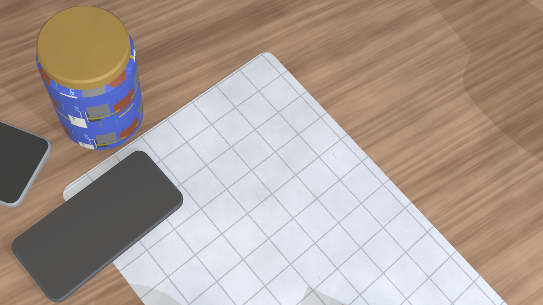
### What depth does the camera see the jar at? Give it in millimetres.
522

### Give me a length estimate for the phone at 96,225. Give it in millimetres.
148

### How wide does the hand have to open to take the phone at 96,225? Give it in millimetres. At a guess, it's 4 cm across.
72

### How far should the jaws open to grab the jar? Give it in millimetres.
78

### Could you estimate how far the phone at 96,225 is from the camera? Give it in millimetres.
602

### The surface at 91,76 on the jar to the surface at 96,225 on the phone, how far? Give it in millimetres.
157

